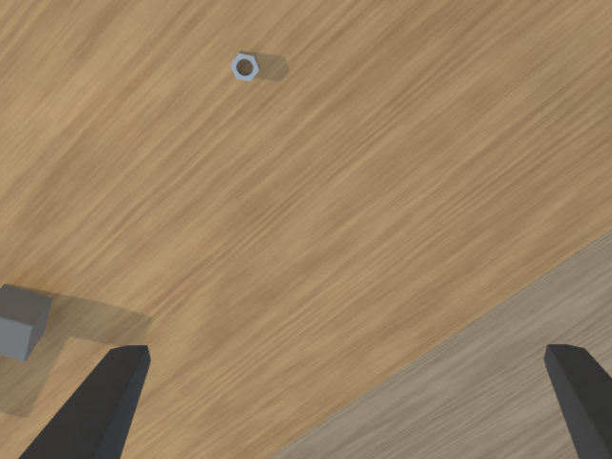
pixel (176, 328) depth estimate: 39 cm
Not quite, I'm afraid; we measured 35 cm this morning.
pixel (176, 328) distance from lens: 35 cm
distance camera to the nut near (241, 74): 27 cm
